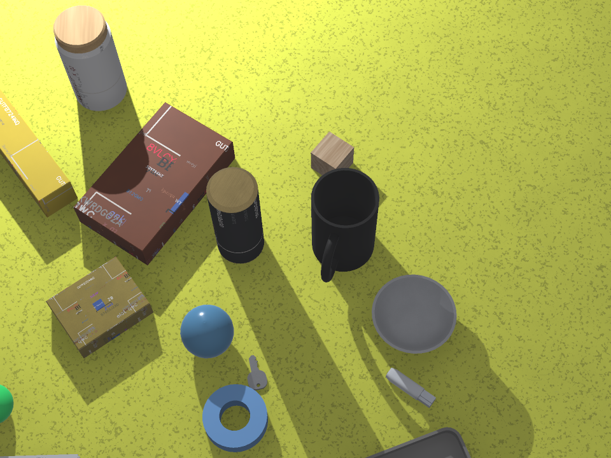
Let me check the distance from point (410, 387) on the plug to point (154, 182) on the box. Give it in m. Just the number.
0.364

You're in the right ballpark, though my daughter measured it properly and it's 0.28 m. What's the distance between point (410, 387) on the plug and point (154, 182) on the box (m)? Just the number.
0.28

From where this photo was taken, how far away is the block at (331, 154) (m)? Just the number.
0.891

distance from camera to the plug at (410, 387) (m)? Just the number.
0.815

